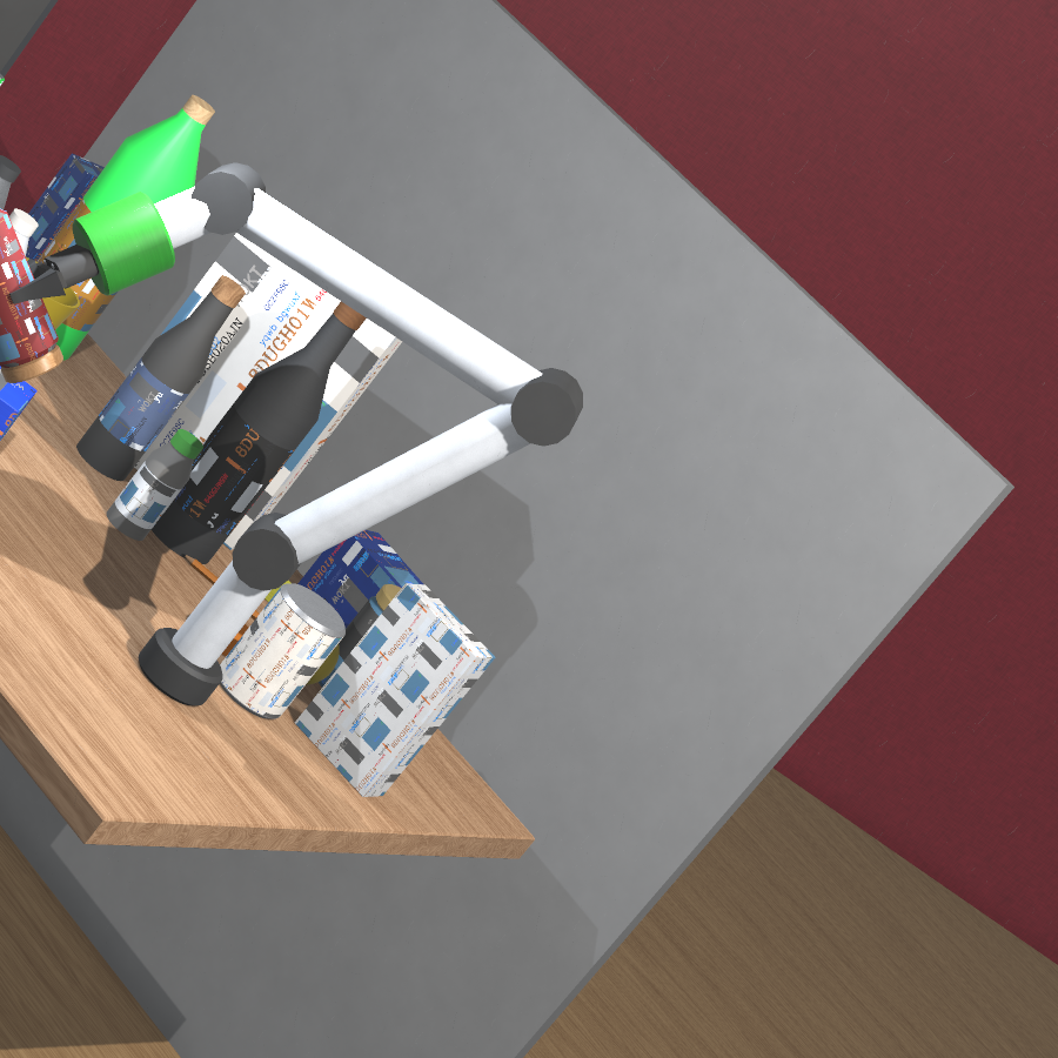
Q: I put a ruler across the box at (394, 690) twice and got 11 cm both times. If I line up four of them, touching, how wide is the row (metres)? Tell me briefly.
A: That comes to 0.44 m.
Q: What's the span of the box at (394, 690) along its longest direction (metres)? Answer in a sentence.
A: The longest visible dimension of the box at (394, 690) is 0.19 m.
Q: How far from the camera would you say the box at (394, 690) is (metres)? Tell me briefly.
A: The scene depth at the box at (394, 690) is 3.05 m.
